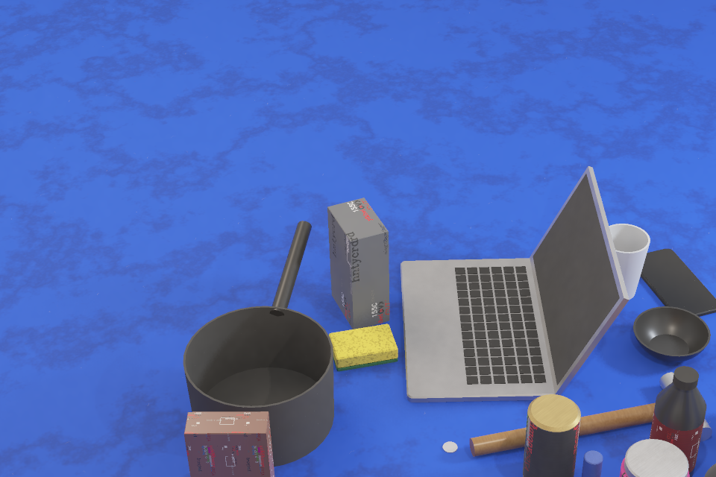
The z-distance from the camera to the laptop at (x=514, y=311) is 1.88 m.
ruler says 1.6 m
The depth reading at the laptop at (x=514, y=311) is 1.6 m.
